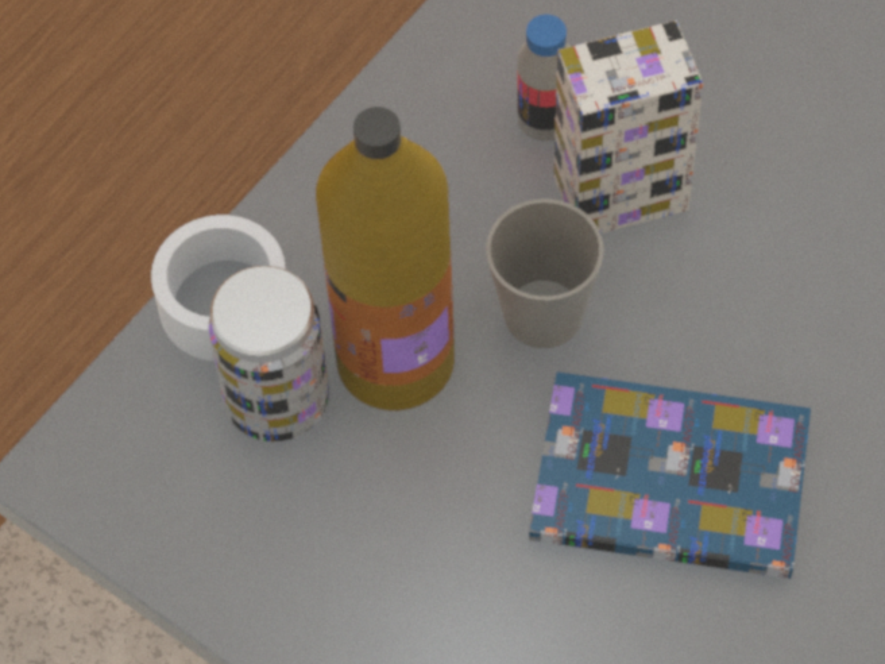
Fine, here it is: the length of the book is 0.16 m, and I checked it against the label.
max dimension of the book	0.16 m
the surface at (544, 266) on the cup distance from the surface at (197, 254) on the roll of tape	0.22 m
